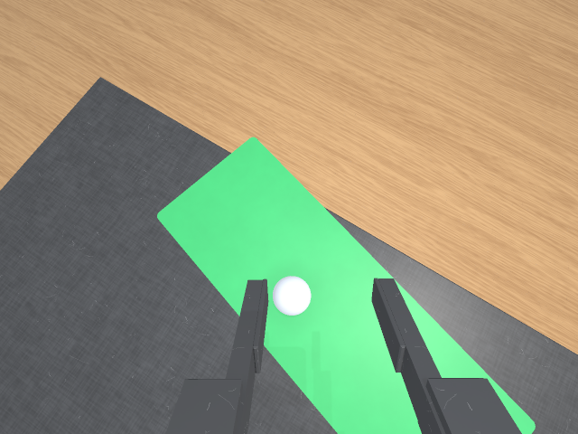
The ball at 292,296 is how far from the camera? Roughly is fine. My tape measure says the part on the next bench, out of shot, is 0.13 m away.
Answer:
Somewhere near 0.43 m.
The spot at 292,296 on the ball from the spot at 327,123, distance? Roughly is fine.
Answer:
Around 1.33 m.
